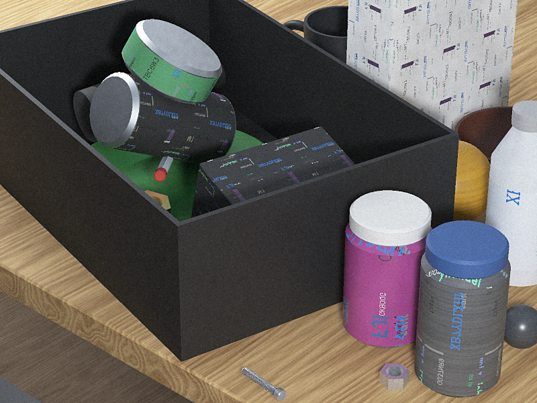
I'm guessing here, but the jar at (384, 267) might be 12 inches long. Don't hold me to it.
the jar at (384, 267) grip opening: 2 inches
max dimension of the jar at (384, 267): 5 inches
